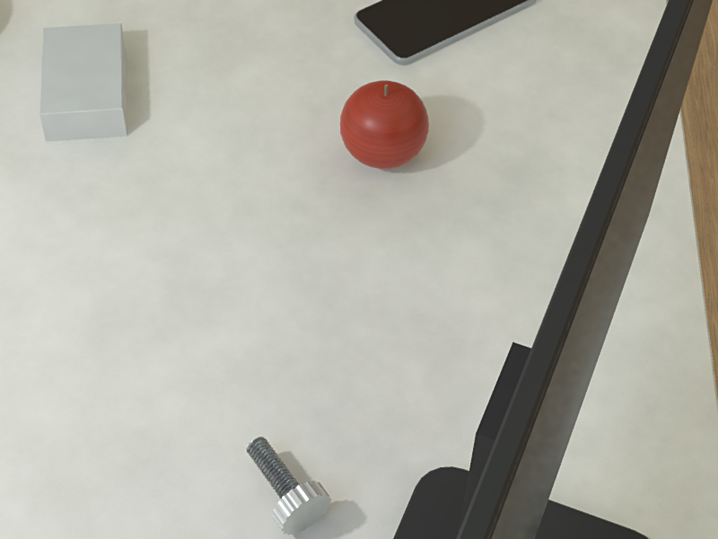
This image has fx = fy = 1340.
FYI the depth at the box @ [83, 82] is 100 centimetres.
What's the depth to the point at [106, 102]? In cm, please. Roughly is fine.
99 centimetres
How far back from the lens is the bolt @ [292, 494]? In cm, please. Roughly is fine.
78 centimetres
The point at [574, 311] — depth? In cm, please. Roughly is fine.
39 centimetres
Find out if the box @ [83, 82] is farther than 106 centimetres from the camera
no
